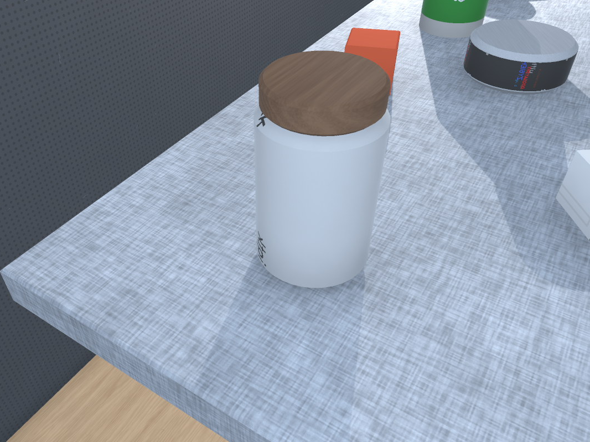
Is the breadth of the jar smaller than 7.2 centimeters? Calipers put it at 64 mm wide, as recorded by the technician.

Yep

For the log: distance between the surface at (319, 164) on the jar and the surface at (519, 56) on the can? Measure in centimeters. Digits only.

31.4

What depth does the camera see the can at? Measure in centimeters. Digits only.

45.8

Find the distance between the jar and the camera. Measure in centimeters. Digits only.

25

